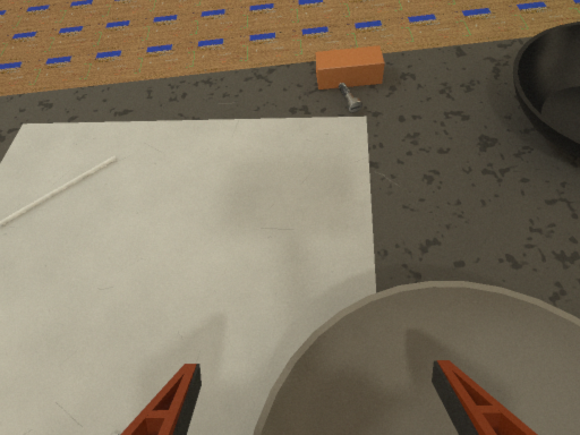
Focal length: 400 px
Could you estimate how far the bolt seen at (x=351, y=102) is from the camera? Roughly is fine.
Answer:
30 centimetres
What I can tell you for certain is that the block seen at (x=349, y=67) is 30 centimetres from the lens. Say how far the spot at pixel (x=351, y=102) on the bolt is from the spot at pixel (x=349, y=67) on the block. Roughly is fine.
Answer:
3 centimetres
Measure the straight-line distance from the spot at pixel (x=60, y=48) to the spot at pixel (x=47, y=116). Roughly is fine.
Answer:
190 centimetres
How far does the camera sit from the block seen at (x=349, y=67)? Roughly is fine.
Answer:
30 centimetres
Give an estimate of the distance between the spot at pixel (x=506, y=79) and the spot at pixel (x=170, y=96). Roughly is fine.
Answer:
27 centimetres
